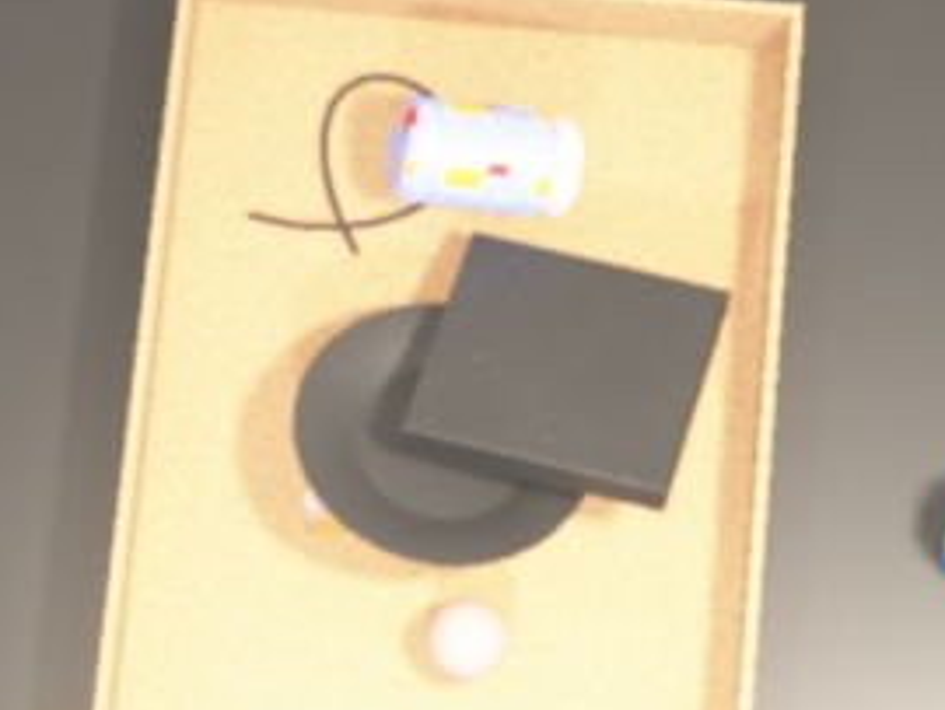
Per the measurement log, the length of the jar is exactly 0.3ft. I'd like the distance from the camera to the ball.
6.3ft

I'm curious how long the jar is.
0.3ft

